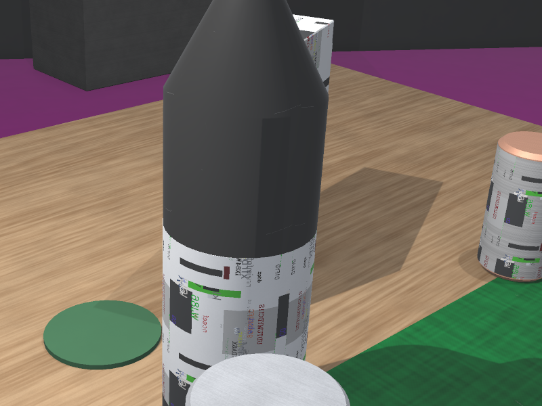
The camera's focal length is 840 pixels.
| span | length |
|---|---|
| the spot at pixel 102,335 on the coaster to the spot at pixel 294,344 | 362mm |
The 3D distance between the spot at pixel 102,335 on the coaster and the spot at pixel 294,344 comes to 362mm.
